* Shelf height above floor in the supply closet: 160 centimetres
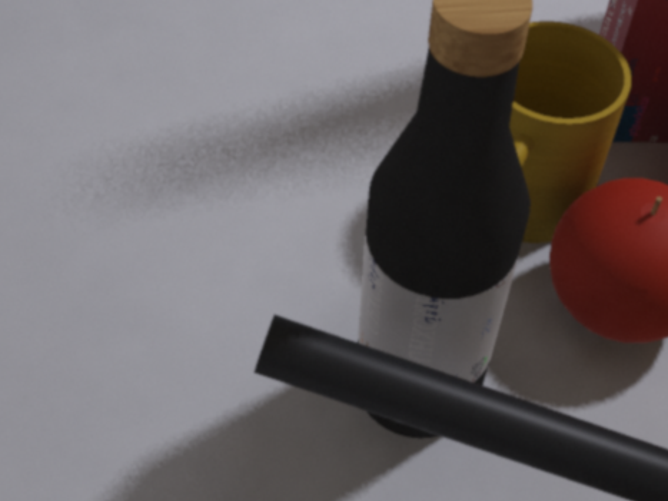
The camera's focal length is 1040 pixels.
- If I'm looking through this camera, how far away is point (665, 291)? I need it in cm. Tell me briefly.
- Roughly 45.7 cm.
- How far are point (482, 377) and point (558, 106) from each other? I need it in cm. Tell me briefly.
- ~17.1 cm
